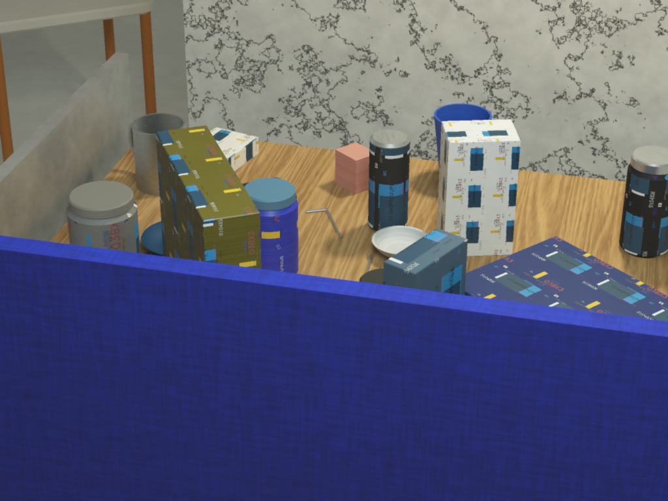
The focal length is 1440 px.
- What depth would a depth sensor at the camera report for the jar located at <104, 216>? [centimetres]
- 176.9 cm
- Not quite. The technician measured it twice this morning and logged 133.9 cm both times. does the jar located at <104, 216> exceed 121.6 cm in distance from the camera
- Yes
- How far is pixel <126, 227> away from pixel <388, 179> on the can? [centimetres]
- 26.2 cm
